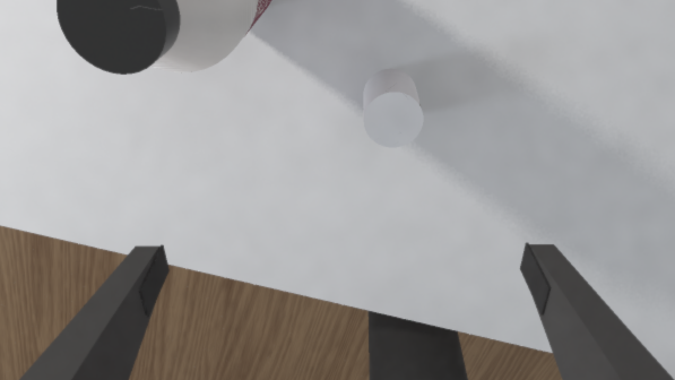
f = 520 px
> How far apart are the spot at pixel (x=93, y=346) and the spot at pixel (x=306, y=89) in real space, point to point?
around 23 cm
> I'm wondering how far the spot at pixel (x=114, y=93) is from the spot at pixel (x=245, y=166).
around 9 cm
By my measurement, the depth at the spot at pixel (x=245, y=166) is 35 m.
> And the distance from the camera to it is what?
That 35 m doesn't fit this picture. I'd estimate 35 cm.
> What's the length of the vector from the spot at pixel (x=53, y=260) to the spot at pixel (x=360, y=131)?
around 114 cm
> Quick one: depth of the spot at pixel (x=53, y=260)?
around 122 cm
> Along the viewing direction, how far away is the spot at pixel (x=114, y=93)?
around 32 cm
